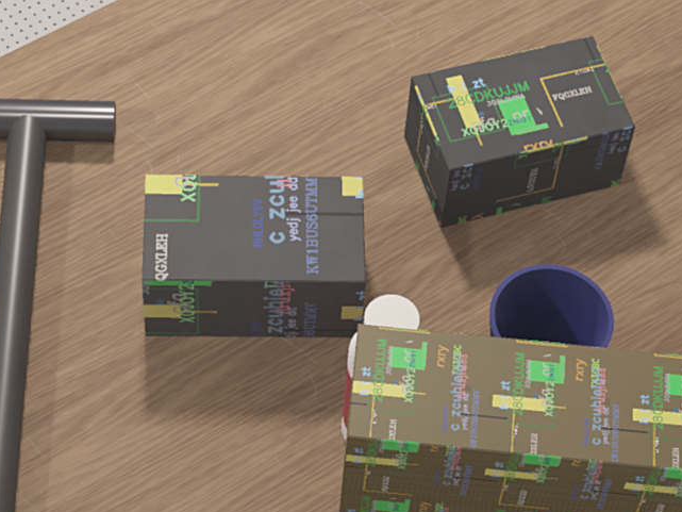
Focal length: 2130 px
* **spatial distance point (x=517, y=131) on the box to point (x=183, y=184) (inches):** 8.2
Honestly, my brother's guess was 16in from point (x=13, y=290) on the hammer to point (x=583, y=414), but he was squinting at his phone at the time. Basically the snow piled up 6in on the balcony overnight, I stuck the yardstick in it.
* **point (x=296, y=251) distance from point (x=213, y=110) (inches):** 6.8
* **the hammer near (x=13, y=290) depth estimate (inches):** 50.5
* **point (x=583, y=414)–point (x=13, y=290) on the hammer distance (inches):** 14.8
